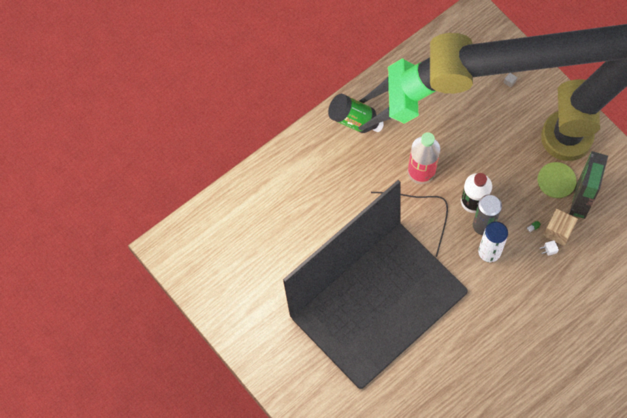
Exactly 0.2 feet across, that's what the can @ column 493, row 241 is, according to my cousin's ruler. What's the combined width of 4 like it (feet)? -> It works out to 0.8 feet.
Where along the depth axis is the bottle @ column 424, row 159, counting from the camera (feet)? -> 12.4 feet from the camera.
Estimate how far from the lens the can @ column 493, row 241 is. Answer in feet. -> The camera is 12.2 feet from the can @ column 493, row 241.
